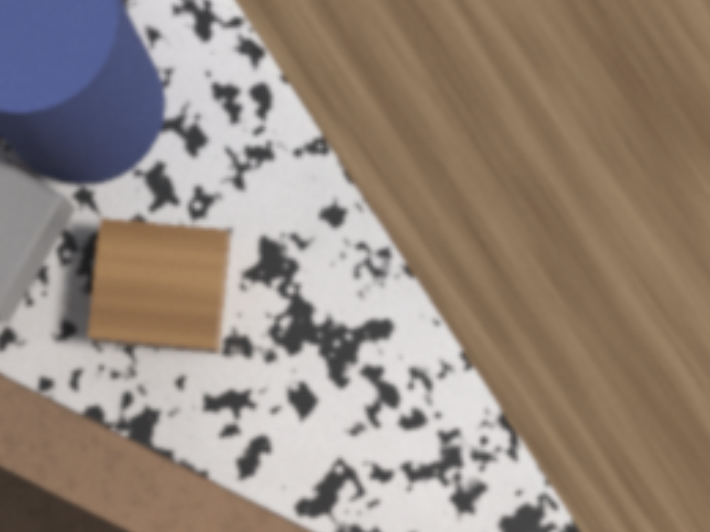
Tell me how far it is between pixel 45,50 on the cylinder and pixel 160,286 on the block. 0.075 metres
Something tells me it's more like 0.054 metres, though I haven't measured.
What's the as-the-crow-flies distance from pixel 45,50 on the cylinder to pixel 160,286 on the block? 0.075 metres
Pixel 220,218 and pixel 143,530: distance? 0.095 metres
